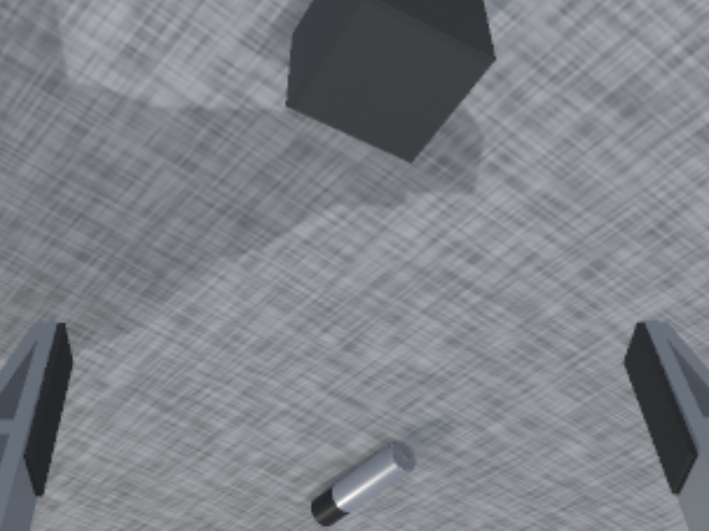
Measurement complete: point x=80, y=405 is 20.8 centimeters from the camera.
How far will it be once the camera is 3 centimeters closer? 17.8 centimeters
